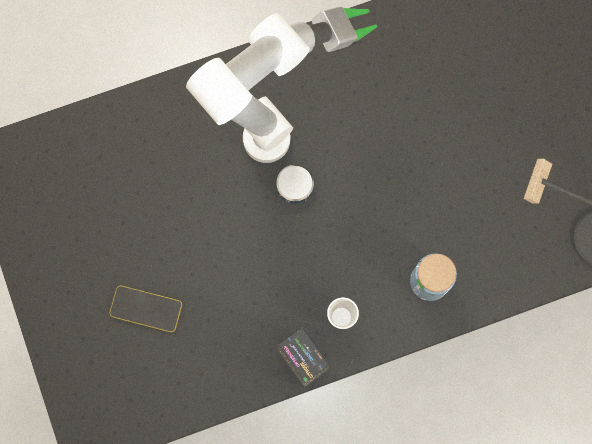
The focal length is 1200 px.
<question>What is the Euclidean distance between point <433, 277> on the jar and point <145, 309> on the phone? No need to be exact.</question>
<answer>approximately 0.6 metres</answer>
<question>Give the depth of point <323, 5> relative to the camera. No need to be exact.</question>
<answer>approximately 3.7 metres</answer>
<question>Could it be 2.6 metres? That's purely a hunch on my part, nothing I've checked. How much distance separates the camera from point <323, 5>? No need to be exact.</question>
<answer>approximately 3.7 metres</answer>
